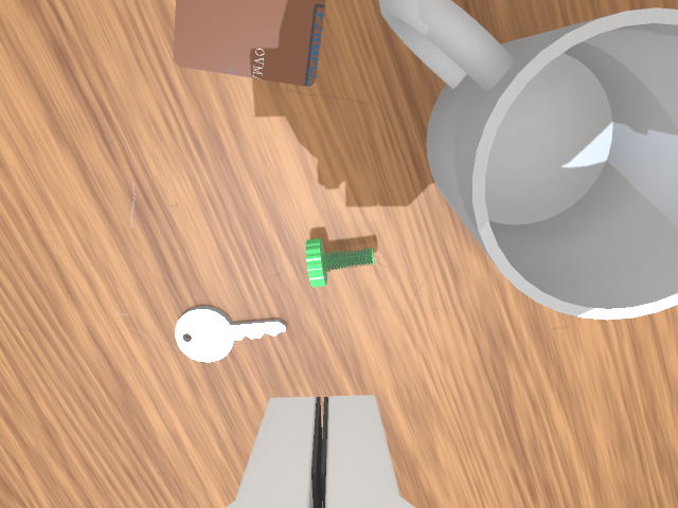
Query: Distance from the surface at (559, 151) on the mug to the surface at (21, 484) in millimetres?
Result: 293 mm
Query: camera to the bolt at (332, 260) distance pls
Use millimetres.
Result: 211 mm
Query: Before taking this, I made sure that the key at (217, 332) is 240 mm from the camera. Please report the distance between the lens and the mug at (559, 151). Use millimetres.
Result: 210 mm
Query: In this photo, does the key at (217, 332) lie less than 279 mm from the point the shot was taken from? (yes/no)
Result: Yes
